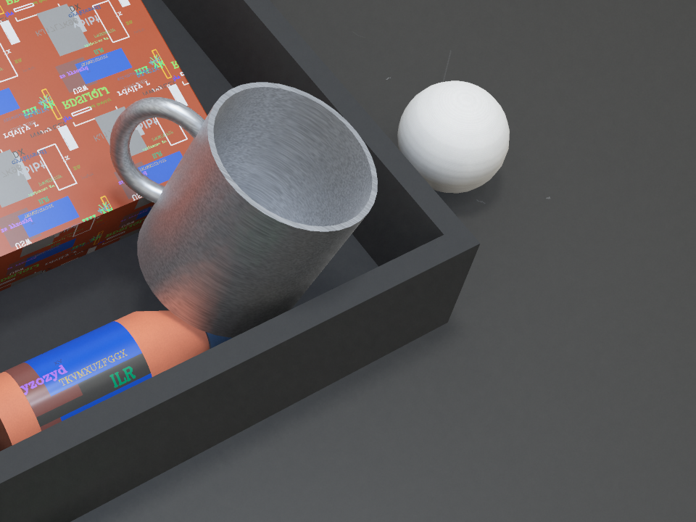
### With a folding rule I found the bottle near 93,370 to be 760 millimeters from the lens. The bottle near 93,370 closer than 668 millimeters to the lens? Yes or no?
No.

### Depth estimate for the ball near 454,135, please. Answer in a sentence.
That's 902 millimeters.

